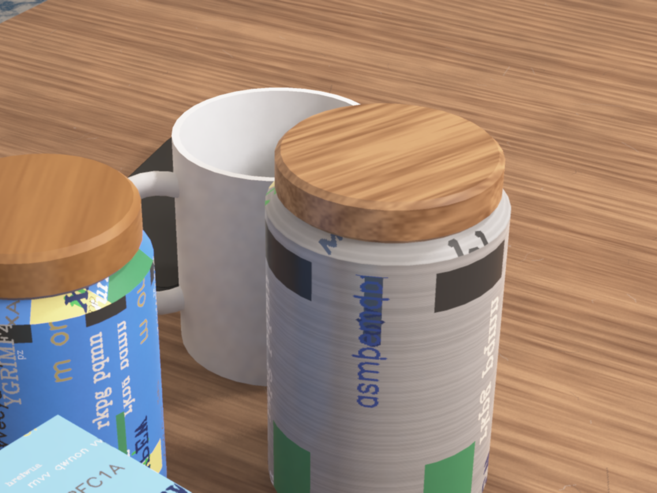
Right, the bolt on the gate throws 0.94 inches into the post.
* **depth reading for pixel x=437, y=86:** 33.6 inches
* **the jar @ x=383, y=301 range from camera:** 17.6 inches
